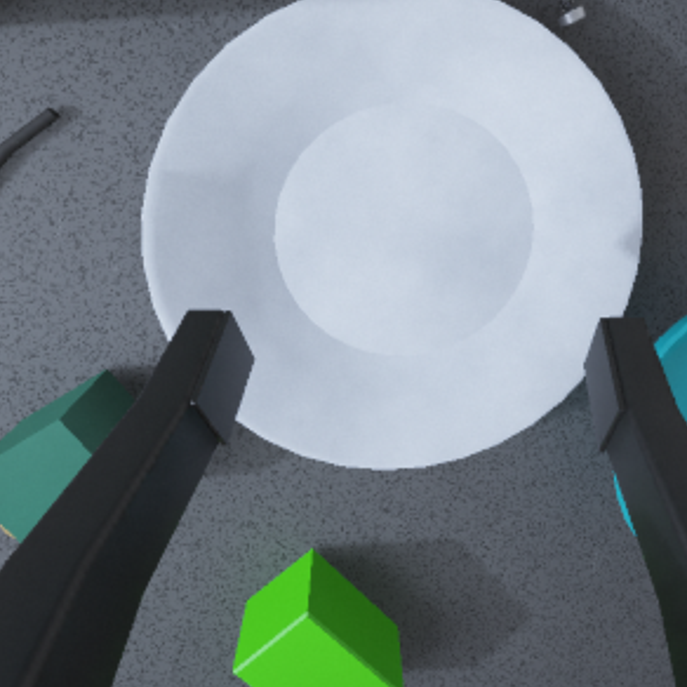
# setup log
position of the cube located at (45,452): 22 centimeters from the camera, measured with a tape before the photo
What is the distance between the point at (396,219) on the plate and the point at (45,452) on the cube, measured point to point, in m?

0.145 m

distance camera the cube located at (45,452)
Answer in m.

0.22 m

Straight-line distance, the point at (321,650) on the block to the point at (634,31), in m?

0.295 m

